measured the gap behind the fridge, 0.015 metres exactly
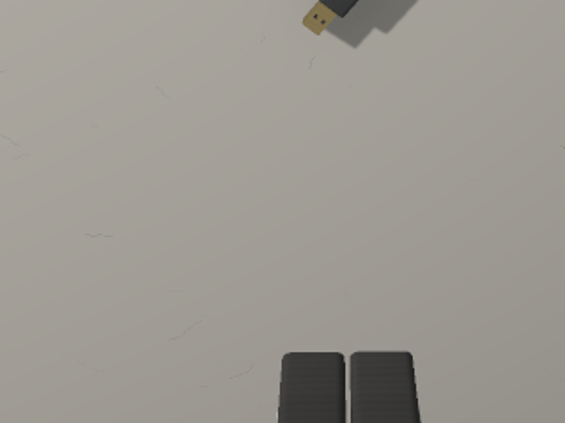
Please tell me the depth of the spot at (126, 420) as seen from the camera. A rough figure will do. Estimated at 0.45 metres.
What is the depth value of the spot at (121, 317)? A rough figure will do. Roughly 0.4 metres.
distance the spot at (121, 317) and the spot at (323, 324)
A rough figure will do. About 0.1 metres.
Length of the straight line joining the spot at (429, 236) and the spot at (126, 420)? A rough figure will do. Somewhere around 0.2 metres.
